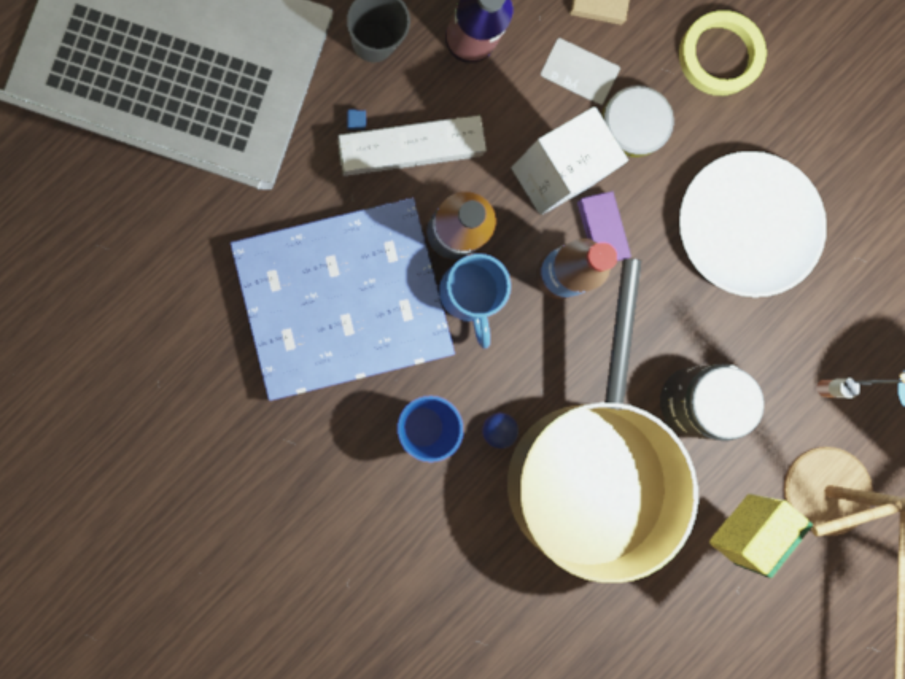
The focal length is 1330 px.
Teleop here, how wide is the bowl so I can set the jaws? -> About 0.6 feet.
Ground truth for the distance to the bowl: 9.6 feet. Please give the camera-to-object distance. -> It's 9.6 feet away.
